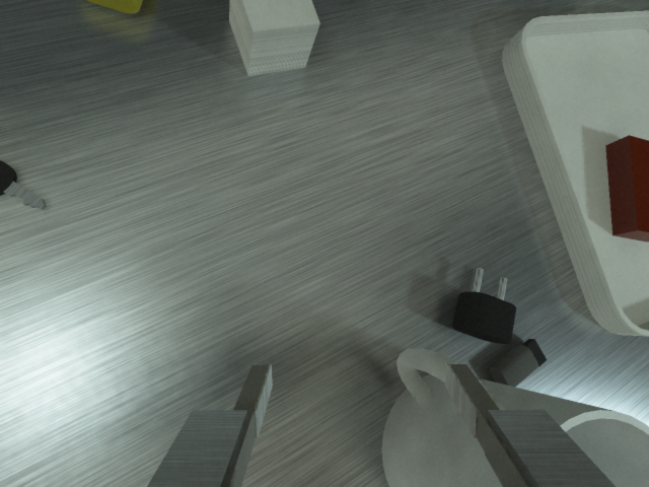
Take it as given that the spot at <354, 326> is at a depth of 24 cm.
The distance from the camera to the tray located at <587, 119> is 33 cm.
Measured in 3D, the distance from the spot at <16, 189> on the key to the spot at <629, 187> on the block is 42 cm.
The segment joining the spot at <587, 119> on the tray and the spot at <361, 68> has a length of 21 cm.
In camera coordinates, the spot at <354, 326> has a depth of 24 cm.
